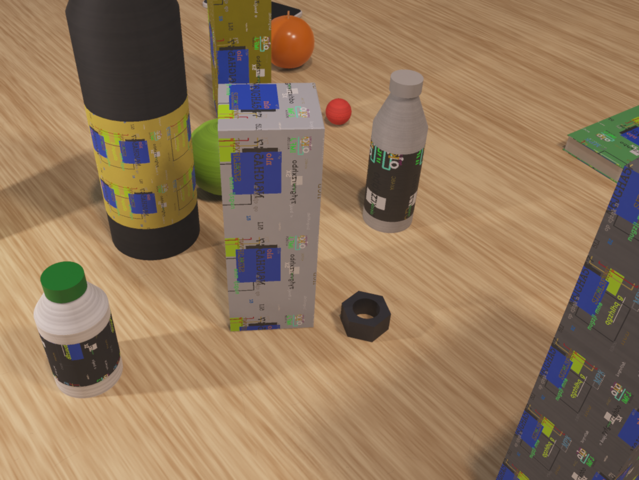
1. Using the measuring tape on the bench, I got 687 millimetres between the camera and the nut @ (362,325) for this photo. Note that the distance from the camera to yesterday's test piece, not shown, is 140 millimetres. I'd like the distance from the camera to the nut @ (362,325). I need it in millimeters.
687 millimetres
